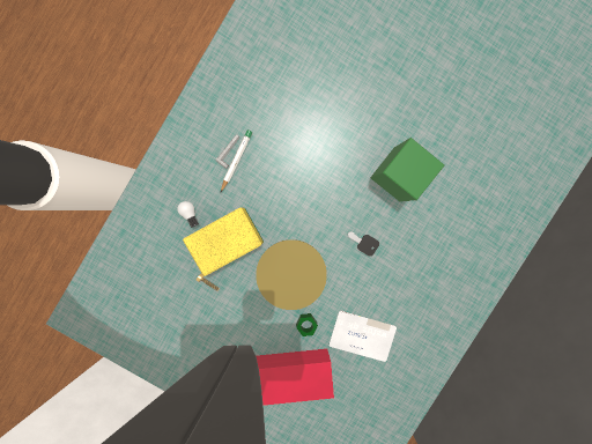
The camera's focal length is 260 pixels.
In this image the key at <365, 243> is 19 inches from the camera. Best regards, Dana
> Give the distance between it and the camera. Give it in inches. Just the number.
19
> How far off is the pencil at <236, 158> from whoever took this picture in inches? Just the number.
18.3
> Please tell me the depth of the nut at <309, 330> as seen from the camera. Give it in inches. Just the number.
19
